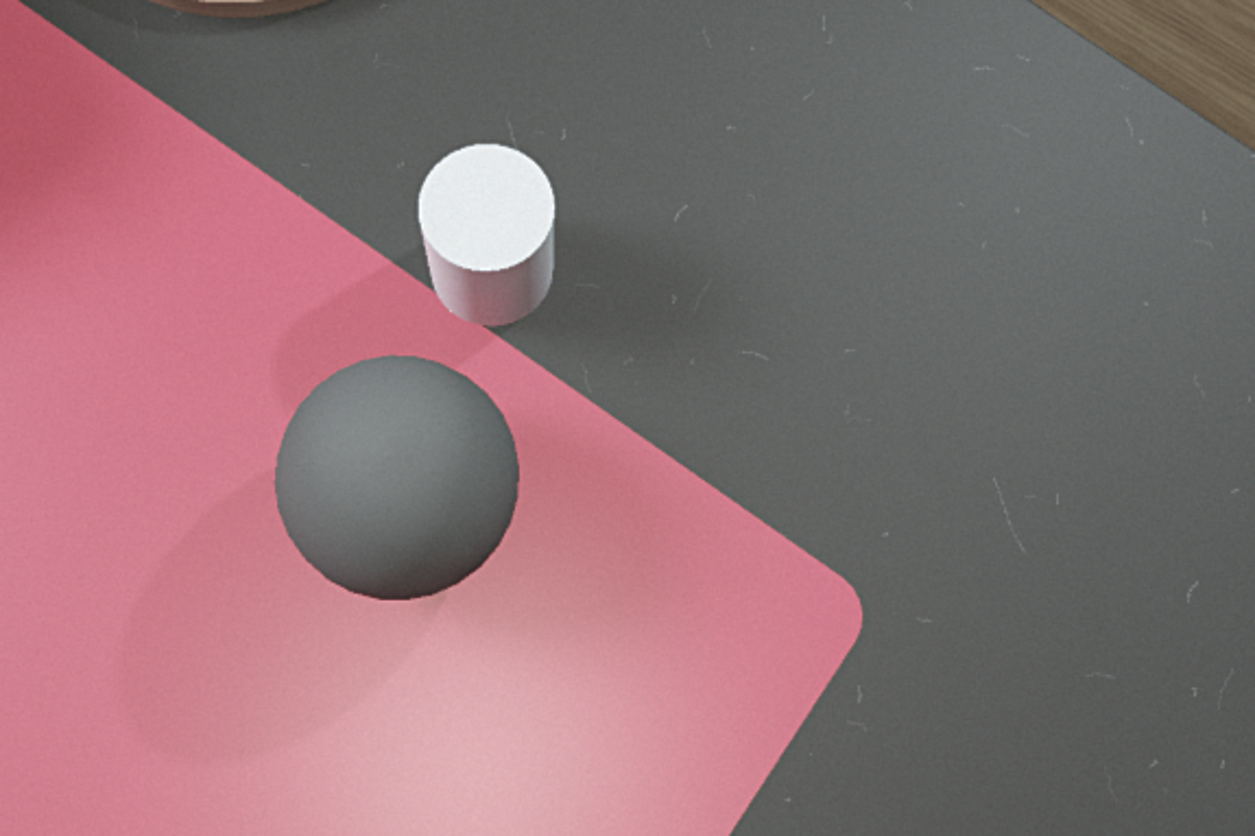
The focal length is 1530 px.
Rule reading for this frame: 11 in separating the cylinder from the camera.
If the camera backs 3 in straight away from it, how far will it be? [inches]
14 in
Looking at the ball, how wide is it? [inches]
1.7 in
